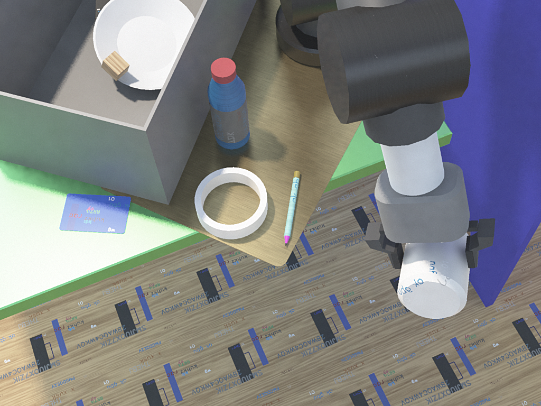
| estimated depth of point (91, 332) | 187 cm |
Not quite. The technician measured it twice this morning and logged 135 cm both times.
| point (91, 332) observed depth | 135 cm |
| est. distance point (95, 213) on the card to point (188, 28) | 22 cm |
